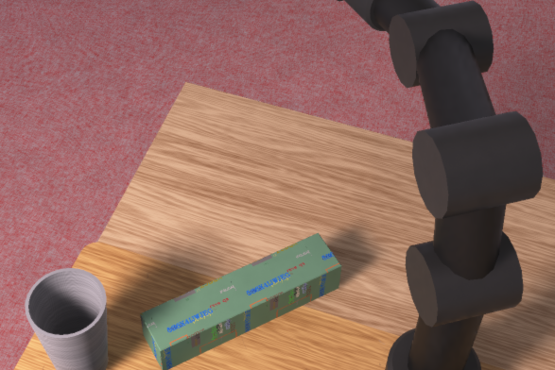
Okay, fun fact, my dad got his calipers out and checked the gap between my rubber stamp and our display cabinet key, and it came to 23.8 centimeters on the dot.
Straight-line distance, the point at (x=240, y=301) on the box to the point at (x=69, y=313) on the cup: 15.8 centimeters.
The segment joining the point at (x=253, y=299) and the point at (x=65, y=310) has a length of 17.3 centimeters.
